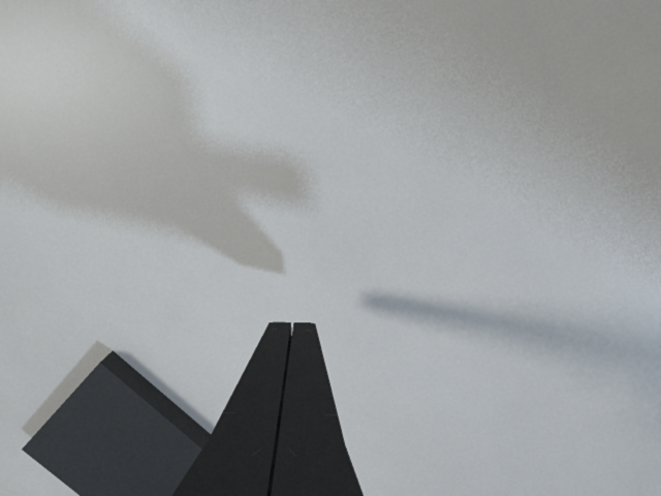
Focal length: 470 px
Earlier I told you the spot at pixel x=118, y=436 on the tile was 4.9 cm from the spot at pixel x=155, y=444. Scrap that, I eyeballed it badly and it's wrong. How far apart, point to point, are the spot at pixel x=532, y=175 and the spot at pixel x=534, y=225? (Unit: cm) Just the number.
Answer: 1.3
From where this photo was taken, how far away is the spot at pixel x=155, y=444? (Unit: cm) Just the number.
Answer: 17.4
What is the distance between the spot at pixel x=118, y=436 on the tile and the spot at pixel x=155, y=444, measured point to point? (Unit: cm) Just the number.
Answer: 1.6
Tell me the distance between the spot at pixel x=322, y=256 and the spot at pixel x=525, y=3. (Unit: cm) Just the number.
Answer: 7.7
